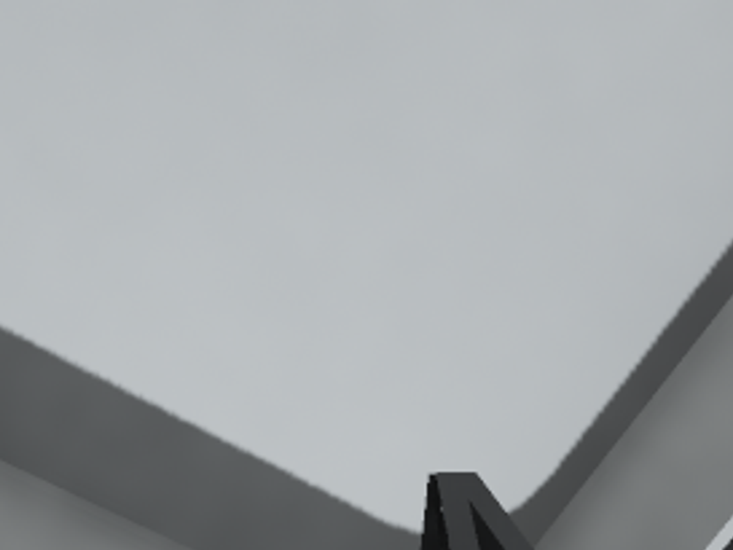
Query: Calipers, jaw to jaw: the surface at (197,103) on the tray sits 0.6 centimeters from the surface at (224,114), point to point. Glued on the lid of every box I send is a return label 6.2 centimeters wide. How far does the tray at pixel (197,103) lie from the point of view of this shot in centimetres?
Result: 25.4
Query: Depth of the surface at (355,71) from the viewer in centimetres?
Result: 26
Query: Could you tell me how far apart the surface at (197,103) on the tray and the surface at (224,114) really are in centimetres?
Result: 0.6
